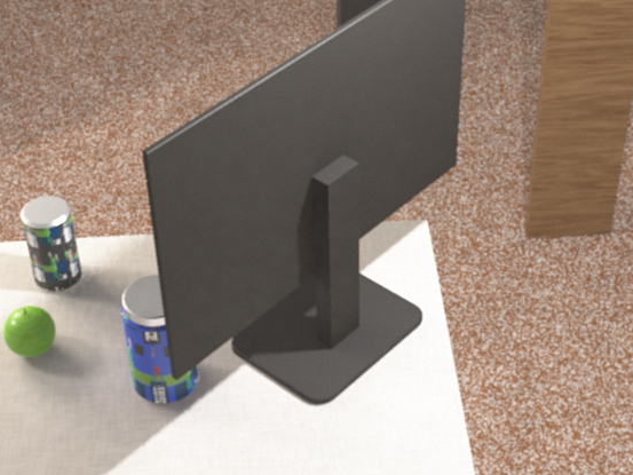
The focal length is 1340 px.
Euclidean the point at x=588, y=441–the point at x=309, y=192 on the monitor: 1.24 m
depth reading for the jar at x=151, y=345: 1.6 m
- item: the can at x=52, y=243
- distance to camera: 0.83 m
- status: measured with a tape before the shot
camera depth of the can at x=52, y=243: 0.83 m
